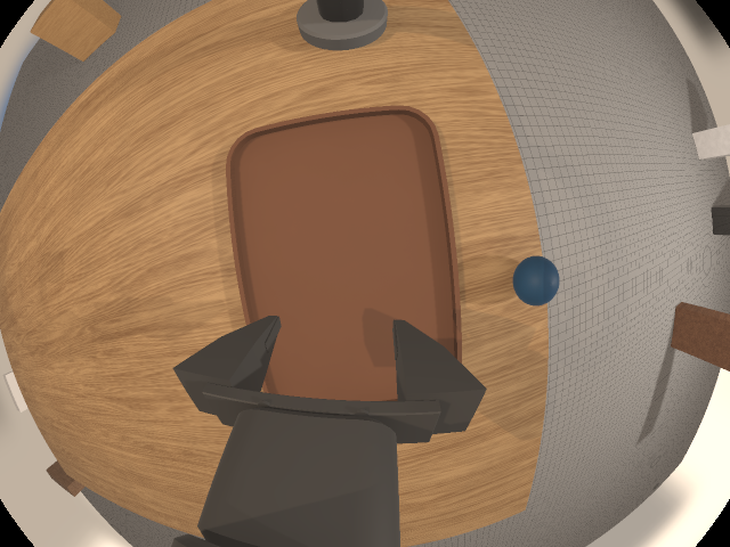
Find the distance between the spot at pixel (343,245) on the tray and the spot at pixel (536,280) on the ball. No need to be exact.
Around 16 cm

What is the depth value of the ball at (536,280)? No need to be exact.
Around 18 cm

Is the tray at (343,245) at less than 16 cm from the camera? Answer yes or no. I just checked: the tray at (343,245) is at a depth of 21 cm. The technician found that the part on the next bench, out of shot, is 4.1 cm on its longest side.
No

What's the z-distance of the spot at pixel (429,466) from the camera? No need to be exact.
Around 24 cm

